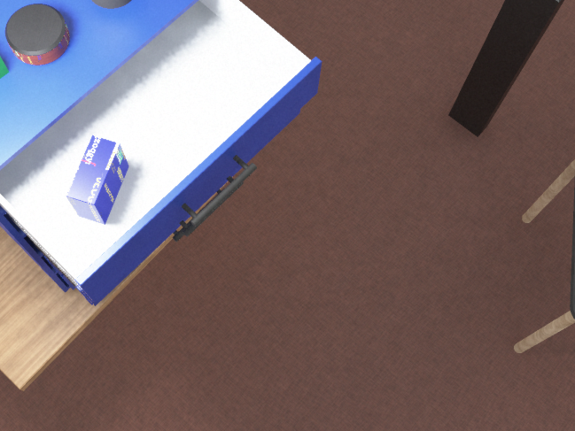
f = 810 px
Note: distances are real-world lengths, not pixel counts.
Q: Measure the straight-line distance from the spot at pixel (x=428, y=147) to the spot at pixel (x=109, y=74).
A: 144.7 centimetres
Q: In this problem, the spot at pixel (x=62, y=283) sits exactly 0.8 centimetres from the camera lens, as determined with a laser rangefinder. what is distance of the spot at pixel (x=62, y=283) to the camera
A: About 156.2 centimetres, going by the photo. Is 0.8 centimetres a typo?
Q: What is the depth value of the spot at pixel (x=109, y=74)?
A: 114.7 centimetres
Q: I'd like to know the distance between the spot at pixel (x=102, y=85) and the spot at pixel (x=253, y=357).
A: 113.1 centimetres
